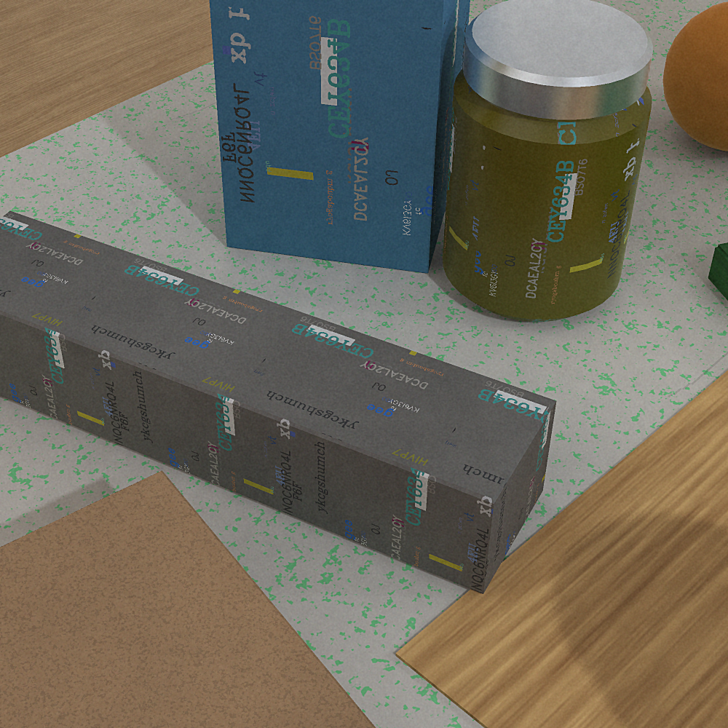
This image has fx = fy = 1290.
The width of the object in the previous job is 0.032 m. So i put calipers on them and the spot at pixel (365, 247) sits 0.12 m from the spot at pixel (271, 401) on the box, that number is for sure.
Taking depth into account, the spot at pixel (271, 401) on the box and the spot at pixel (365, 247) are 0.12 m apart.
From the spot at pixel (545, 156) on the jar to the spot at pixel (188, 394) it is 0.13 m.
